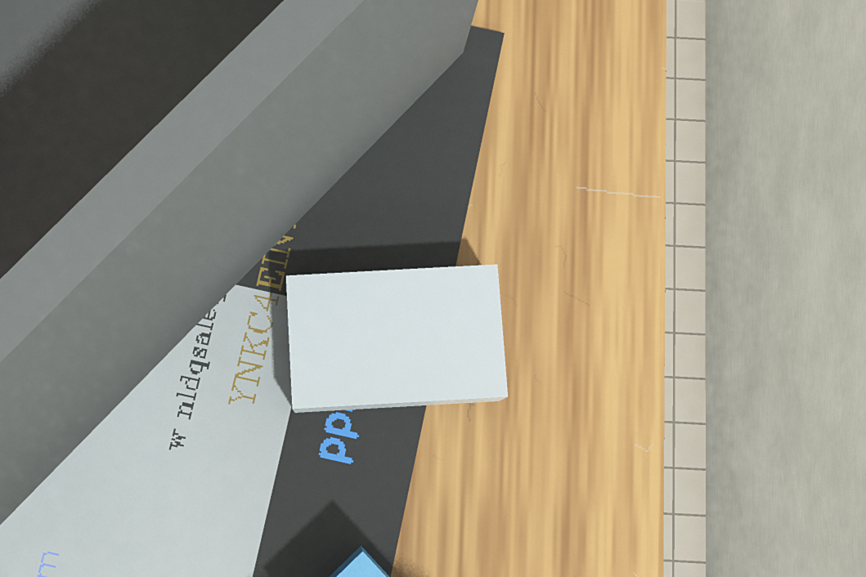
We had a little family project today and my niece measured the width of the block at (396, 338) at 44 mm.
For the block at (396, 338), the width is 44 mm.
